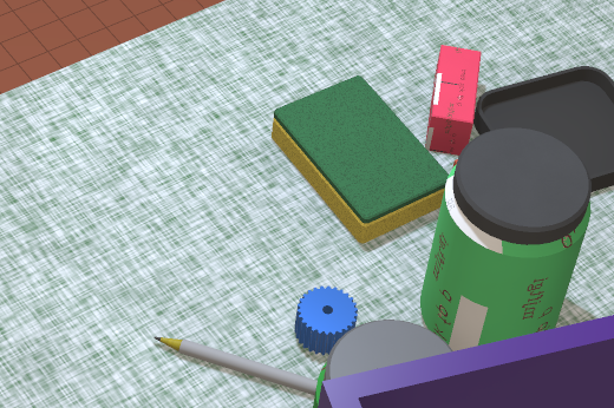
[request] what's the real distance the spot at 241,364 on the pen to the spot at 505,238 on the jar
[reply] 173 mm
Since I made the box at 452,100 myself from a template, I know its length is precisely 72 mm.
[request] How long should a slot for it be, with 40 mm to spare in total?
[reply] 112 mm
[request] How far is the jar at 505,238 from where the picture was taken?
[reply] 1001 mm
